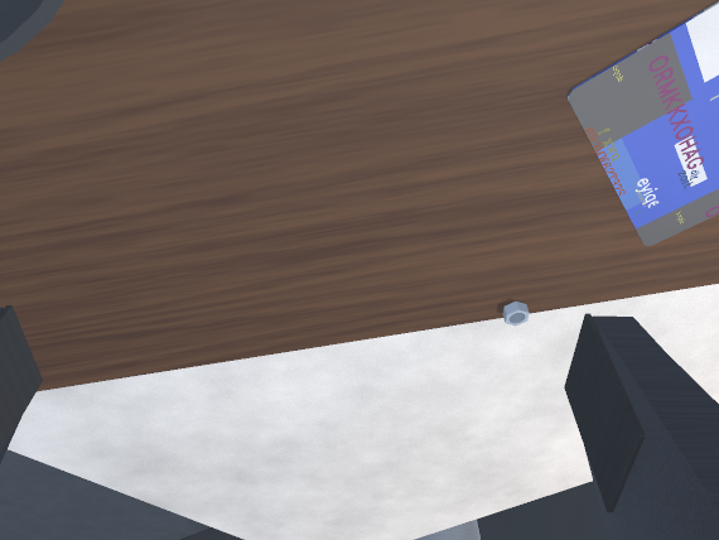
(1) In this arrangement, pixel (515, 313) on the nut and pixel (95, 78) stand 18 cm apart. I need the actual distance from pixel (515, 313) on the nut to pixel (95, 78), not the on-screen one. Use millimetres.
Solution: 180 millimetres
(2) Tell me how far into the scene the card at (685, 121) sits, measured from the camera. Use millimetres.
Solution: approx. 202 millimetres
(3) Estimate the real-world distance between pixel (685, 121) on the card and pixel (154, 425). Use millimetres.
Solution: approx. 271 millimetres
